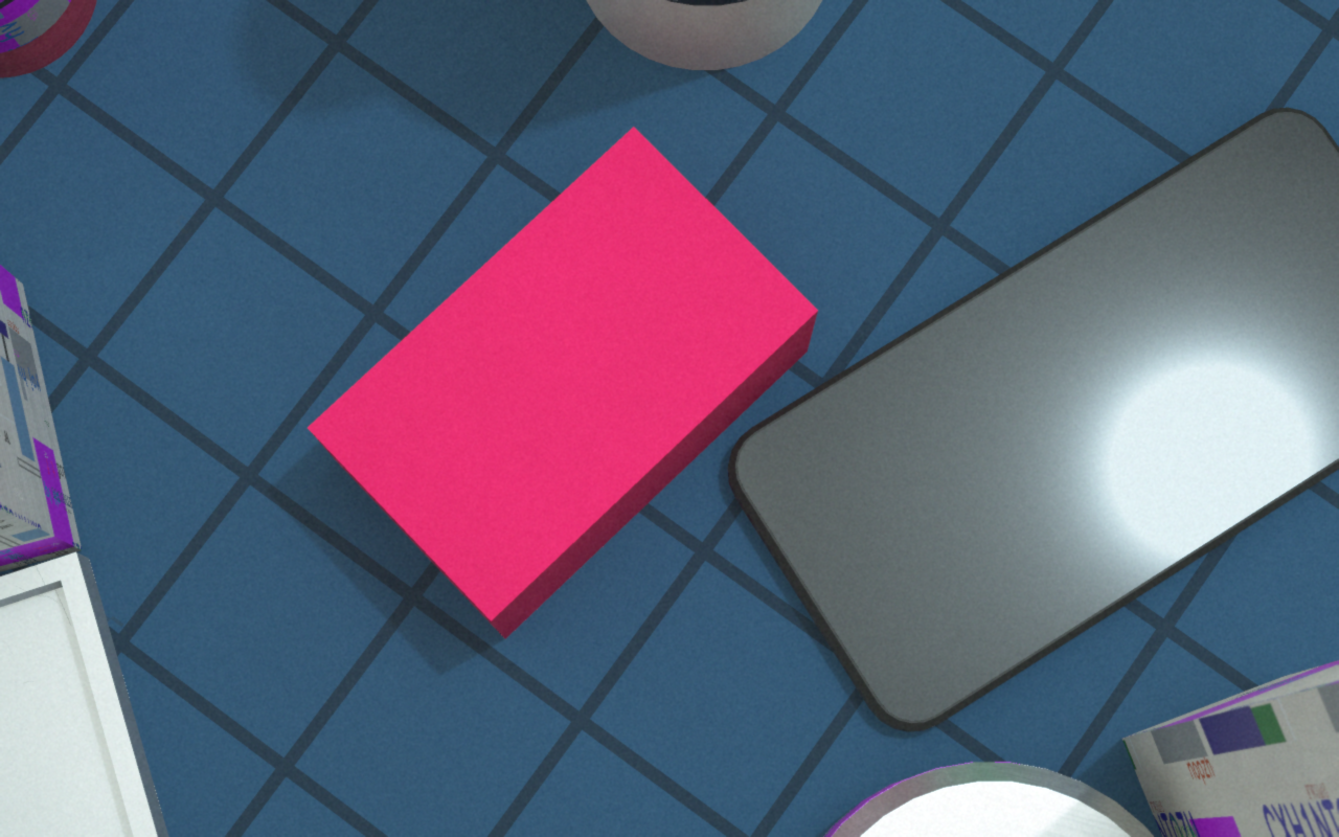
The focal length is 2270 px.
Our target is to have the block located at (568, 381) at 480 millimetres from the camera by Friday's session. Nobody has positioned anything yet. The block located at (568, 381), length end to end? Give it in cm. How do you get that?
Depth ≈ 46.1 cm
Endpoints: (406, 533), (731, 224)
Size in the image = sqrt((731 - 406)^2 + (533 - 224)^2) = 448 px
Physical size = depth * size in the image / focal length = 46.1 * 448 / 2270 = 9.1 cm
